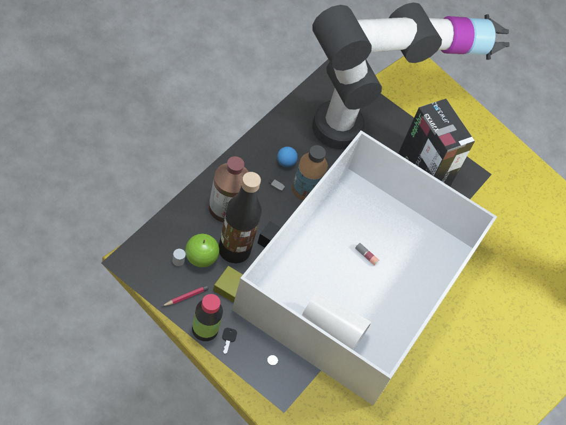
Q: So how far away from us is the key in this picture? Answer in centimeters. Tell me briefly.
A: The depth of the key is 180 cm.
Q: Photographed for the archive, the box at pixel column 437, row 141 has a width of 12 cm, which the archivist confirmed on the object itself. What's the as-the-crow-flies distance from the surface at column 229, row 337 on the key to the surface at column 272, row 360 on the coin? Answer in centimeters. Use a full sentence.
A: Taking depth into account, the surface at column 229, row 337 on the key and the surface at column 272, row 360 on the coin are 8 cm apart.
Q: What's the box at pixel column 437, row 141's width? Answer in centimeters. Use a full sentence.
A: The physical width of the box at pixel column 437, row 141 comes out to 12 cm.
